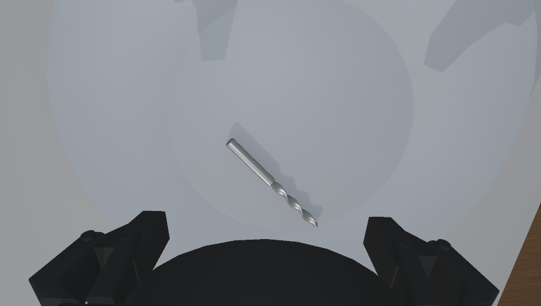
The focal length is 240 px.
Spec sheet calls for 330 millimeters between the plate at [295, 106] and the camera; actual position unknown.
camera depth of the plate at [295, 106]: 135 millimeters
